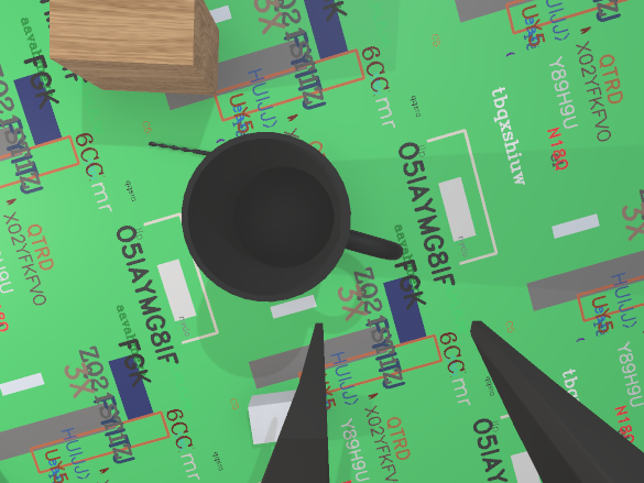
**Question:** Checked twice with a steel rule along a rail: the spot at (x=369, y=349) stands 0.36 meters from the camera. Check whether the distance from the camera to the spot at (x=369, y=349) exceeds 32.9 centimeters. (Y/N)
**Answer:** Y

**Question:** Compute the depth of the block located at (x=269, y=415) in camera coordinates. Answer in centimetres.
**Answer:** 34 centimeters

